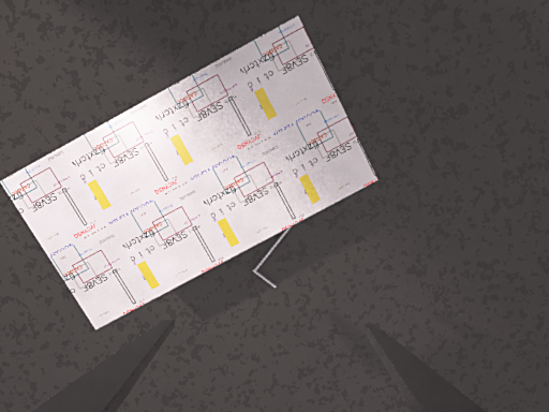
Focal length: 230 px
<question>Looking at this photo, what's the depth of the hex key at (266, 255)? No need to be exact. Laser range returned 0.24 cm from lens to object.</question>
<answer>I think there's been a mix-up: it looks like 0.24 m, not 0.24 cm.</answer>
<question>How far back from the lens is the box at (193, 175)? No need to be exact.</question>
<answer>0.15 m.</answer>
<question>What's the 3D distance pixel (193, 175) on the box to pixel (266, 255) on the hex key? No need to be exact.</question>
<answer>0.13 m.</answer>
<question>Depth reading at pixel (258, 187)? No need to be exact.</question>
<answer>0.15 m.</answer>
